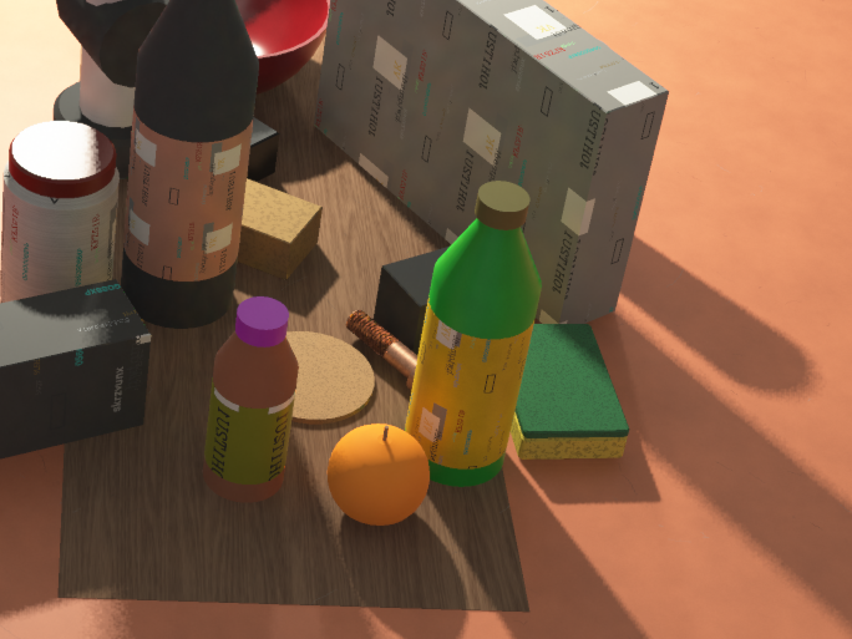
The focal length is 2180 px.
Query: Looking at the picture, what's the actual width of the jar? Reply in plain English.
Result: Roughly 7 cm.
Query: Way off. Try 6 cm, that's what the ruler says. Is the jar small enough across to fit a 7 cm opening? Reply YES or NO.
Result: YES
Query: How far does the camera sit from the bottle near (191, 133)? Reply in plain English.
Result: The camera is 113 cm from the bottle near (191, 133).
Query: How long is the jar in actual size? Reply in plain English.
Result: It's 9 cm long.
